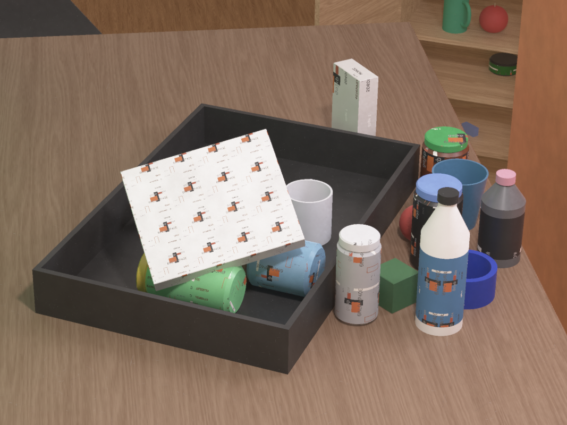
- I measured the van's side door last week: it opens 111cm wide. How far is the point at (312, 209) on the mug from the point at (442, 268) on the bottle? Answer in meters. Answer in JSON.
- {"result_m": 0.3}
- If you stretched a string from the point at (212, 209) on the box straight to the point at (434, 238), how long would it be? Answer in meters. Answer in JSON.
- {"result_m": 0.33}
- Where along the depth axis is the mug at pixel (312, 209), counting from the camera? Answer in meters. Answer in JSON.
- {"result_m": 2.52}
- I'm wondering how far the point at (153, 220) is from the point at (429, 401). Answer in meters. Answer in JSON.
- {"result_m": 0.49}
